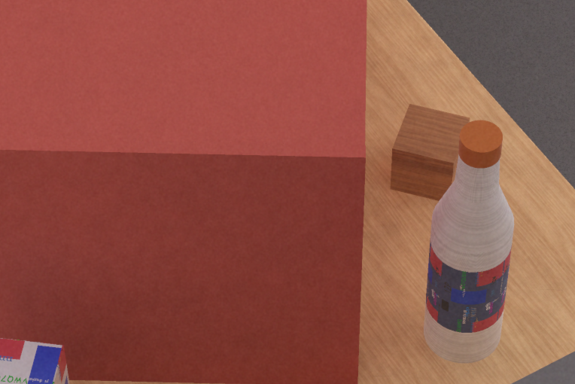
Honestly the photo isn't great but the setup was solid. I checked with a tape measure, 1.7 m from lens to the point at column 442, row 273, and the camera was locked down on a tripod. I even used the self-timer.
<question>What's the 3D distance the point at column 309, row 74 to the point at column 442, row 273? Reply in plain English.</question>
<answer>Straight-line distance, the point at column 309, row 74 to the point at column 442, row 273: 0.2 m.</answer>
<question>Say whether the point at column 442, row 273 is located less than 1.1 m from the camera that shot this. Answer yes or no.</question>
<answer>no</answer>
